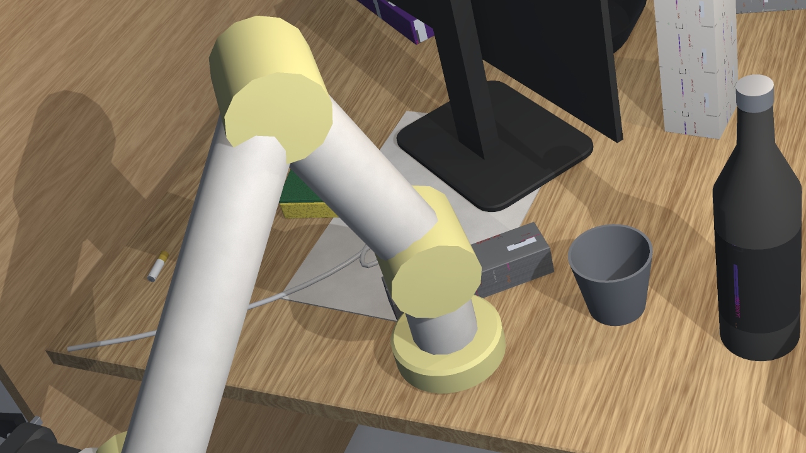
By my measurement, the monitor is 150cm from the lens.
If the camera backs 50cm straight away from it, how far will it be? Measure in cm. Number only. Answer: 200
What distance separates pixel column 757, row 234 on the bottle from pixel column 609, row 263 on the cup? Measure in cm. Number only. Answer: 23.5
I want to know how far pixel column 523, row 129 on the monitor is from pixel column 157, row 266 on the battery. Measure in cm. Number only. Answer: 49.4
